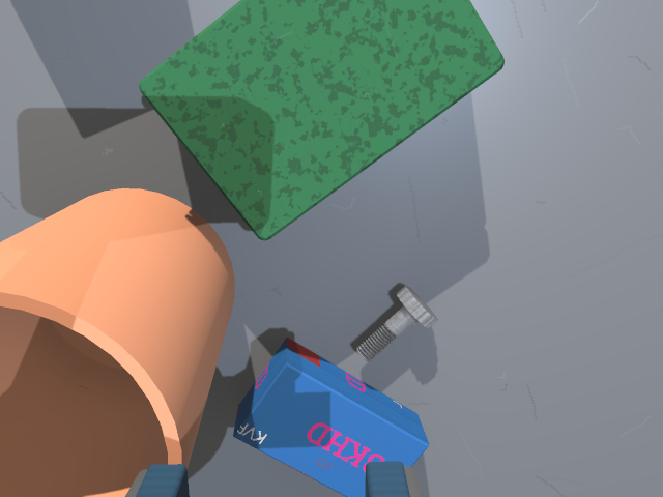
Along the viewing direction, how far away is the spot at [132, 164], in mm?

214 millimeters.

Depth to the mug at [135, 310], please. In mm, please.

128 millimeters.

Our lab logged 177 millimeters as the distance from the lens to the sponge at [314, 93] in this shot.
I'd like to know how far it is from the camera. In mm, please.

177 millimeters.

